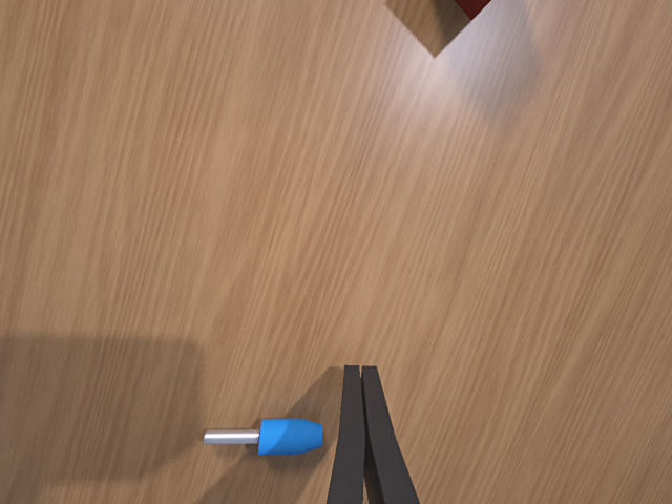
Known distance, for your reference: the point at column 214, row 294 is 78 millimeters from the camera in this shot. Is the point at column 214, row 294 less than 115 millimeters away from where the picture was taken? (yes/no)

yes

